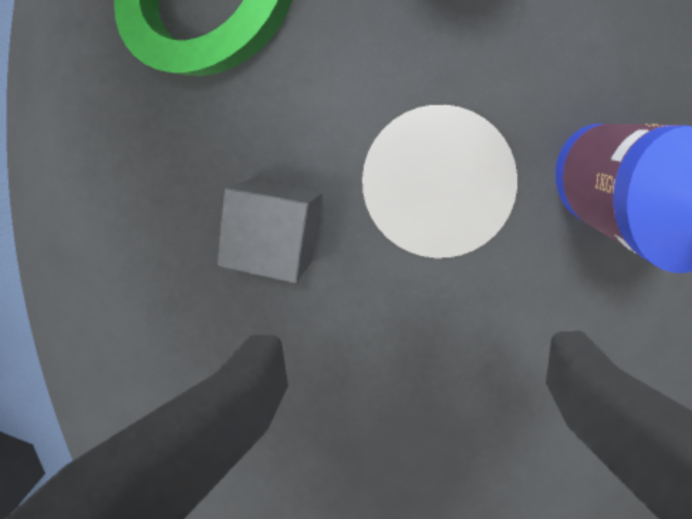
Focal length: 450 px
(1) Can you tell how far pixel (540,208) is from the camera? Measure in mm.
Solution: Around 252 millimetres.
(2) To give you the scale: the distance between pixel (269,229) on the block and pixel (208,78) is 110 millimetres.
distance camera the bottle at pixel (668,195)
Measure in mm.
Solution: The camera is 137 millimetres from the bottle at pixel (668,195).
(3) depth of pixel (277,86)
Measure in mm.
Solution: The depth is 259 millimetres.
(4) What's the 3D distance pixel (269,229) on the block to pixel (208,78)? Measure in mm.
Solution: I get 110 millimetres.
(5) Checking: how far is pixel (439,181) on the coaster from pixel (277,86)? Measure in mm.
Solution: I get 113 millimetres.
